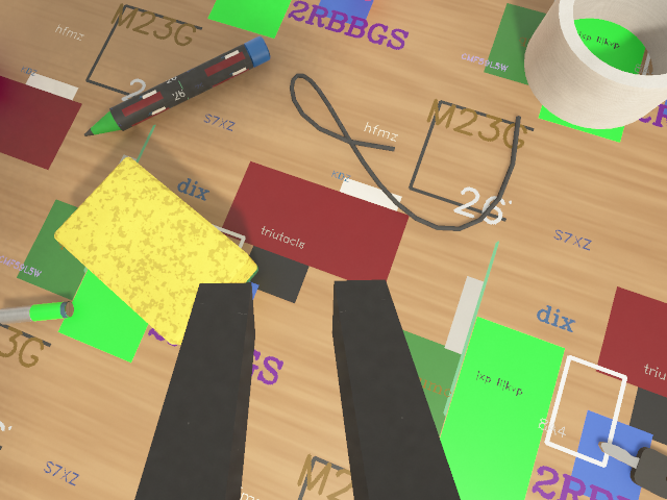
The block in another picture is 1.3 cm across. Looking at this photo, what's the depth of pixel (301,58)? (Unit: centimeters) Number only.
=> 32.2
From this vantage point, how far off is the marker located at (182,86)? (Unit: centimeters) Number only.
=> 30
